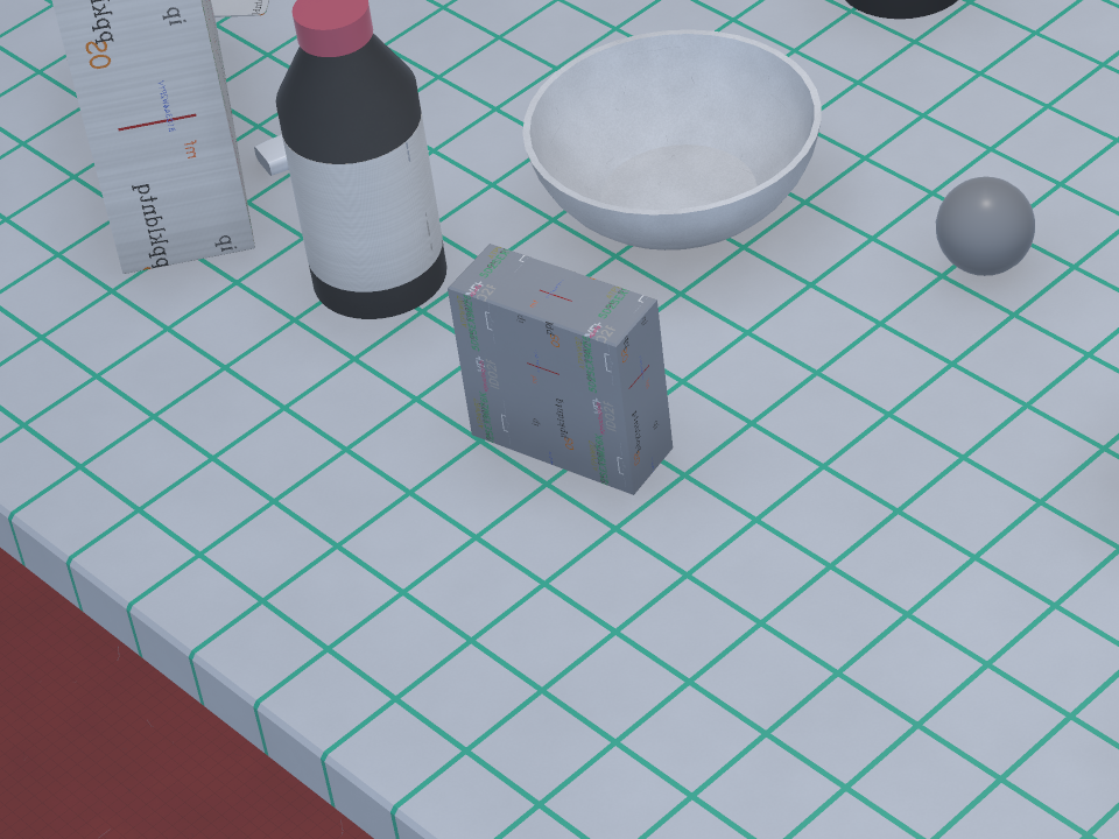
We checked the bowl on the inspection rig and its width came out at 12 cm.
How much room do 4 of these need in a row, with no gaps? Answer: 48 cm.
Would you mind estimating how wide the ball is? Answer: 3.9 cm.
